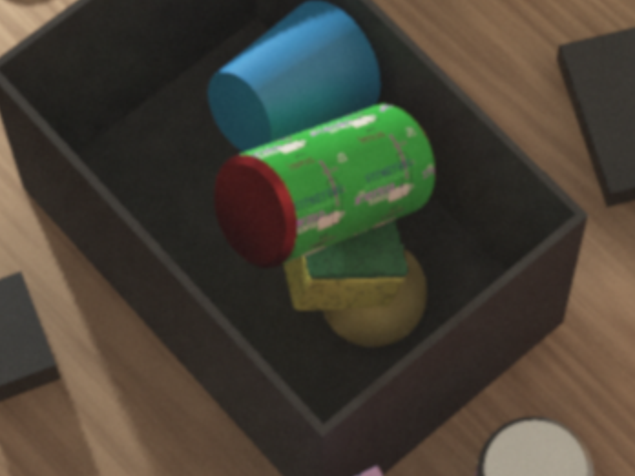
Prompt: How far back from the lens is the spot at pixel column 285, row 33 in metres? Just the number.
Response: 1.38

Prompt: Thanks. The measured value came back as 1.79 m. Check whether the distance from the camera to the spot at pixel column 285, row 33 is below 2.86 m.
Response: yes

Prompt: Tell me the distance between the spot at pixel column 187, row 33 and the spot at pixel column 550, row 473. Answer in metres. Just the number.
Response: 0.51

